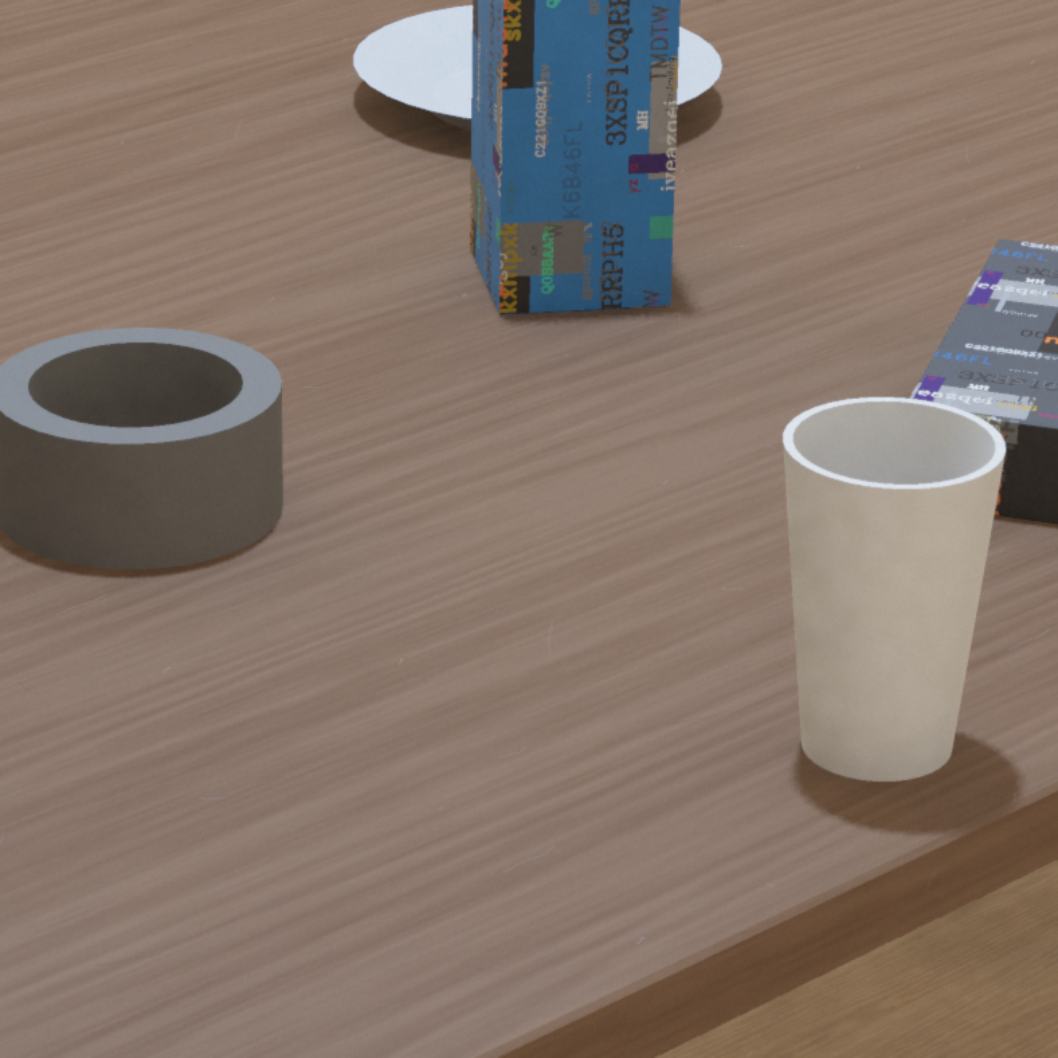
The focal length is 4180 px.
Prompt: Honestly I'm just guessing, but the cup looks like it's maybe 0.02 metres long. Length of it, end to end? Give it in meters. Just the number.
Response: 0.12

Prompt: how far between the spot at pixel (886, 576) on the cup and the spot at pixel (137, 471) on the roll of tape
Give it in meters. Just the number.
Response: 0.29

